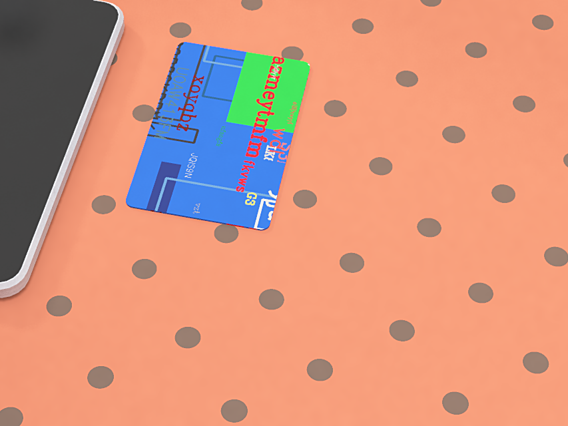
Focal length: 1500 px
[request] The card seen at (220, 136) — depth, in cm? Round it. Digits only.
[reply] 57
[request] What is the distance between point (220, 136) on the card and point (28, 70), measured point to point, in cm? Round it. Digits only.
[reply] 8
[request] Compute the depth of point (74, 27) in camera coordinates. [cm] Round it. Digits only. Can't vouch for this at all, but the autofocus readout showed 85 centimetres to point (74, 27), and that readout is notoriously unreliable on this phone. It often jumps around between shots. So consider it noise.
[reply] 59
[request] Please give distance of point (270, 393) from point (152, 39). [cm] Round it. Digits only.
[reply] 17
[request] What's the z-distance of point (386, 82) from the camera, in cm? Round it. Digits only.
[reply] 59
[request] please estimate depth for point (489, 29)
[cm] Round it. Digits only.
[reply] 61
